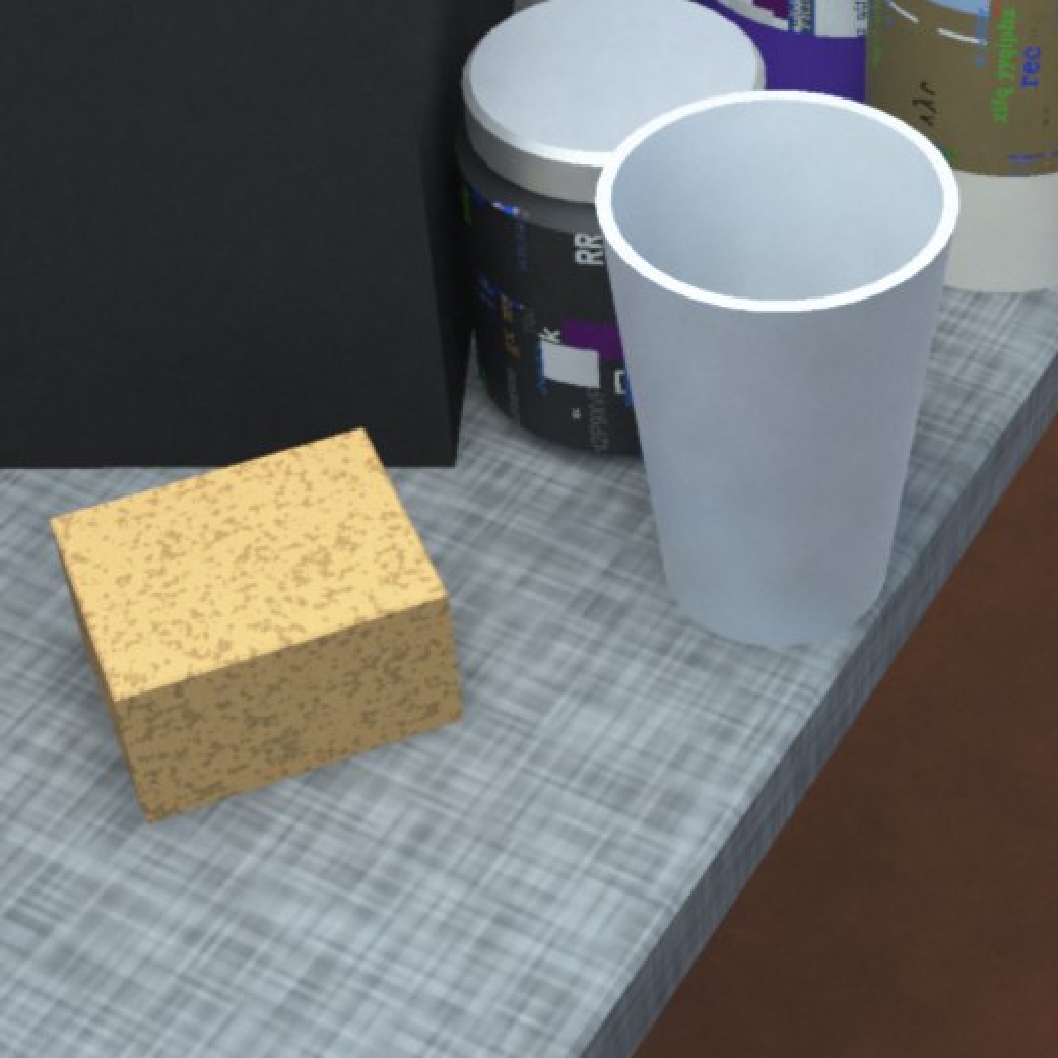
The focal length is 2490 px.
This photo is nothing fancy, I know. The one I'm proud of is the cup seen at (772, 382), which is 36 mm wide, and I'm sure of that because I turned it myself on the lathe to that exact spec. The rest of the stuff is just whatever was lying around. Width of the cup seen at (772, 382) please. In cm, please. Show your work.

Actual span ≈ 3.6 cm (from the question)
No estimate is needed, so the answer is 3.6 cm.
